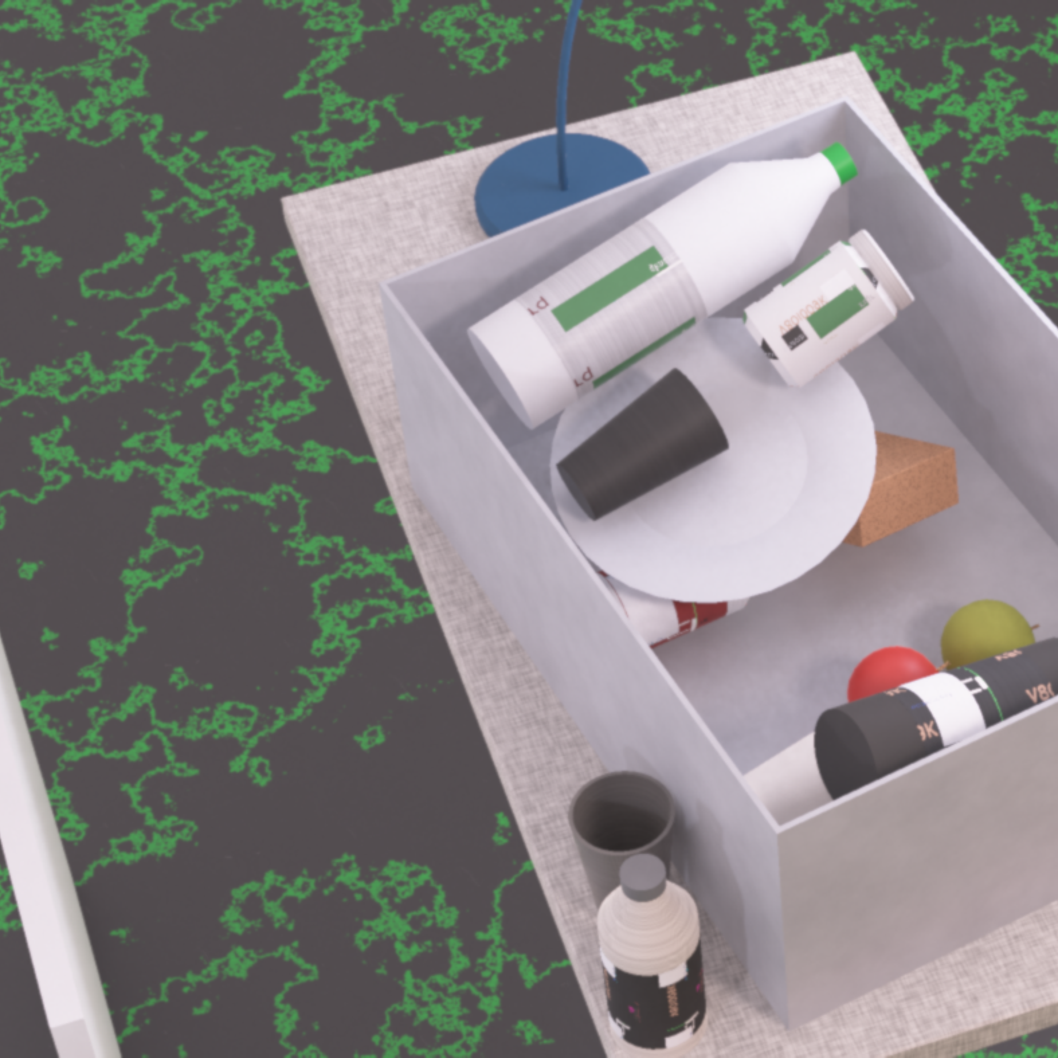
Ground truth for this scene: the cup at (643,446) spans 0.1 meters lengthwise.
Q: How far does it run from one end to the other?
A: 0.1 meters
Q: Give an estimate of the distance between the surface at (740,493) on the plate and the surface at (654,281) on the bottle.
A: 0.14 meters
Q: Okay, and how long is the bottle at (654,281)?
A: 0.27 meters
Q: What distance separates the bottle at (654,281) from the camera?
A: 2.29 meters
